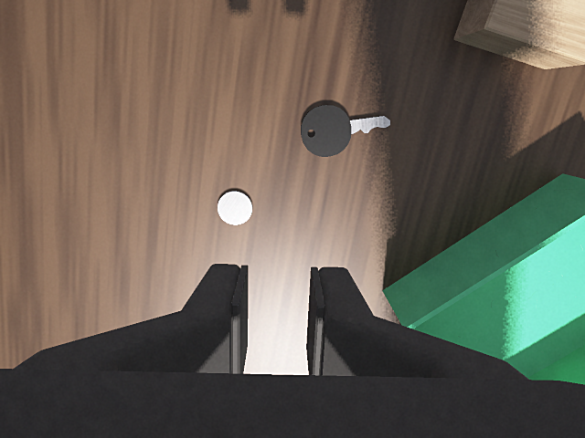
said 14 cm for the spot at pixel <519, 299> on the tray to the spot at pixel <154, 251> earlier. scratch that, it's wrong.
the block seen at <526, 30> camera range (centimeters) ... 17
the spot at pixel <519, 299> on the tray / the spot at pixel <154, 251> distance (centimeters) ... 22
